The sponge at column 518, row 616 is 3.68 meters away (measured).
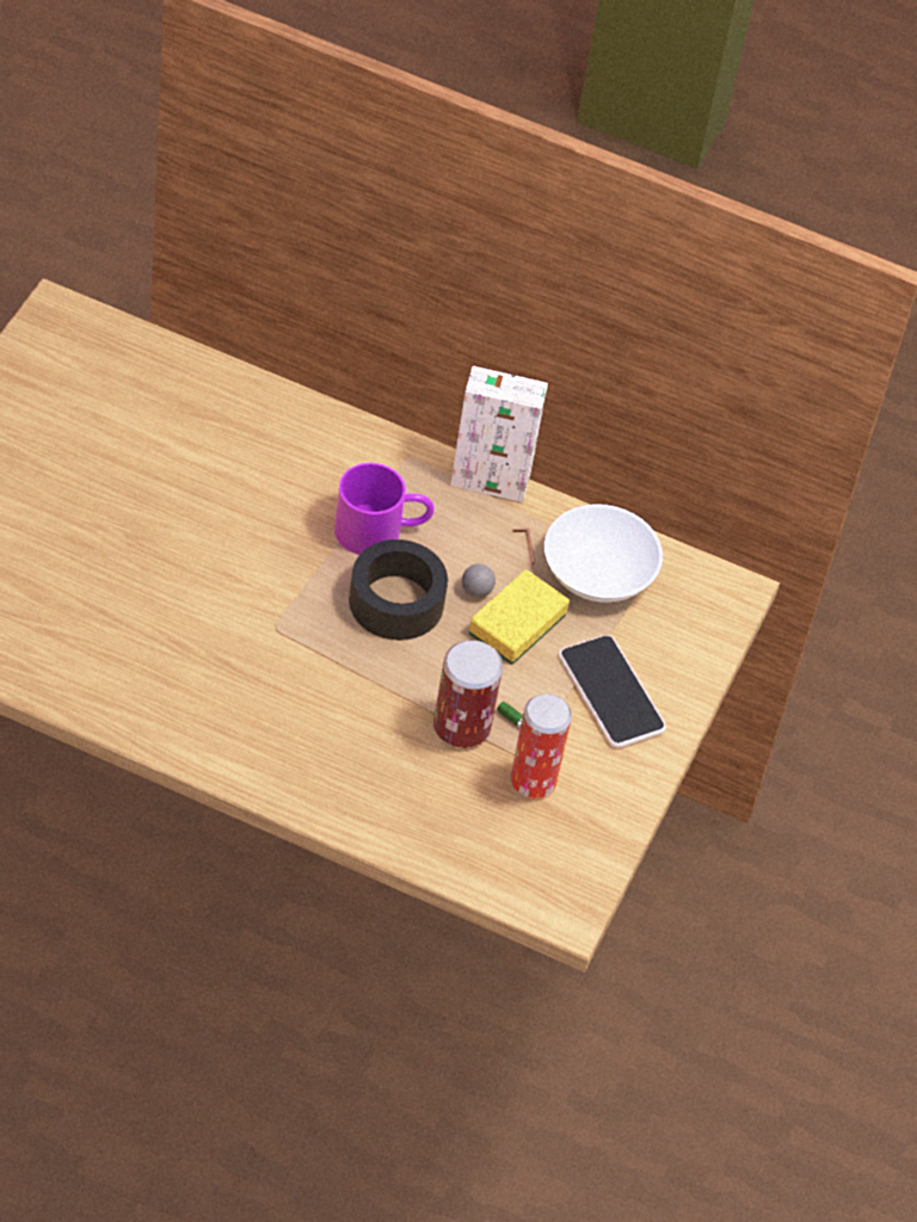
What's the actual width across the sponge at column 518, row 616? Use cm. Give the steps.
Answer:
Distance from the camera ≈ 368.0 cm (from the question)
Edge pixels: (498, 594), (539, 639)
Apparent span = √((539 − 498)² + (639 − 594)²) = 61 px
Focal length ≈ 3200 px
Real span = distance from the camera × apparent span ÷ focal length = 368.0 × 61 ÷ 3200 = 7.0 cm
